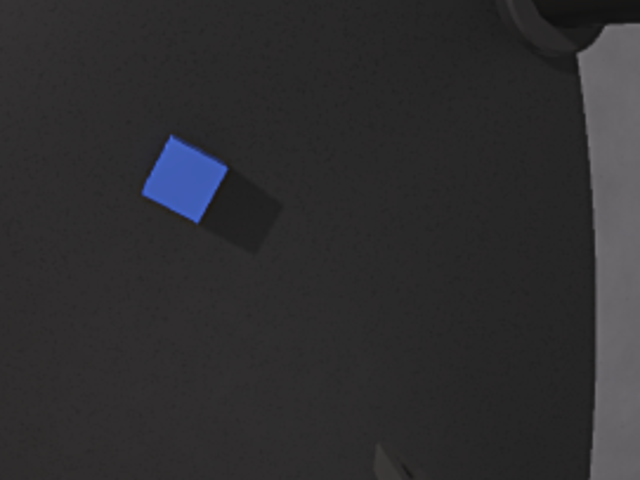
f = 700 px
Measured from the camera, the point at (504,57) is 49cm away.
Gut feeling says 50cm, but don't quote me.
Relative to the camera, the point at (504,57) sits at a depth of 49cm.
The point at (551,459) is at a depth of 57cm.
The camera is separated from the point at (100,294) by 47cm.
